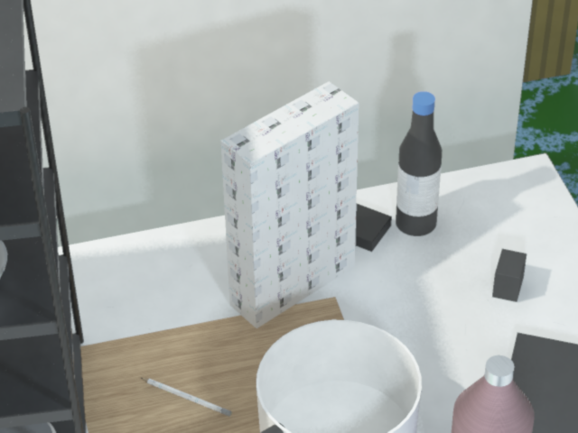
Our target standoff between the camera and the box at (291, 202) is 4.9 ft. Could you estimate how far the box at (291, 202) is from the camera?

About 6.4 ft

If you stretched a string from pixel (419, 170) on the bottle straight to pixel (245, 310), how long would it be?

About 1 ft

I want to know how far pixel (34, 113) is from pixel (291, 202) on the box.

About 1.3 ft

